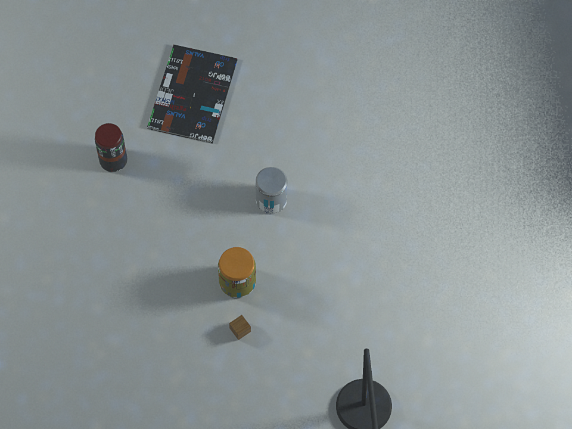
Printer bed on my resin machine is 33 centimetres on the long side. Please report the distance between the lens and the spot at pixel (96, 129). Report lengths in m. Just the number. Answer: 3.62
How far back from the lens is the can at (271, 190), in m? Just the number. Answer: 3.59
